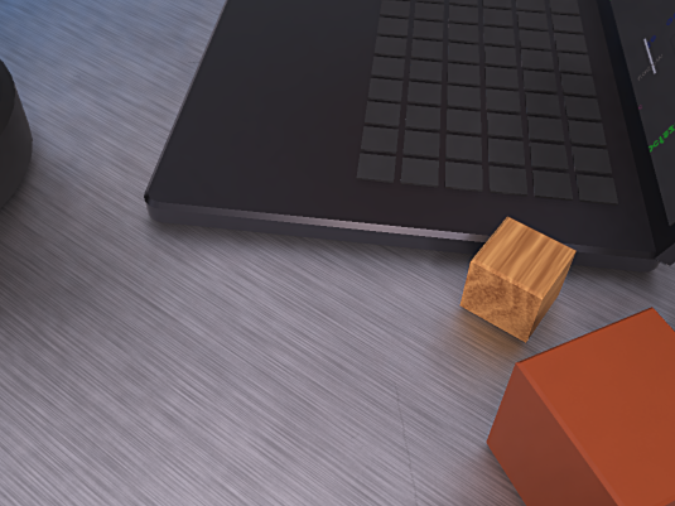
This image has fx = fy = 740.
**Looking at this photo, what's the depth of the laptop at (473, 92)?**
Roughly 358 millimetres.

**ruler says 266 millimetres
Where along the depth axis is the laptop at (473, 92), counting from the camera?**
266 millimetres.

